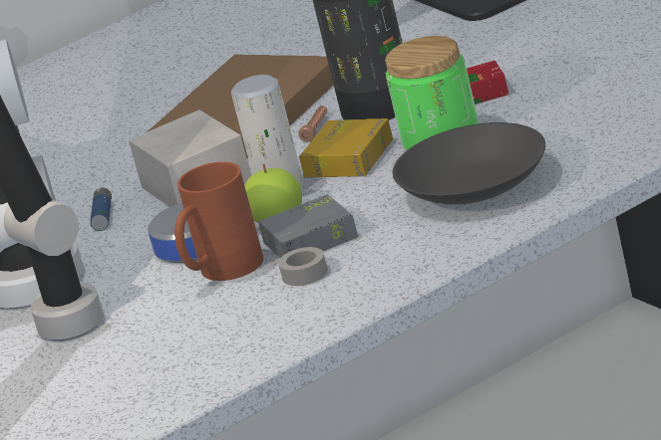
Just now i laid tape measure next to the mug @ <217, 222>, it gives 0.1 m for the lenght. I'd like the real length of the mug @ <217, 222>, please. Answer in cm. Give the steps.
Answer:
True size ≈ 10.0 cm (from the question)
Answer: 10.0 cm
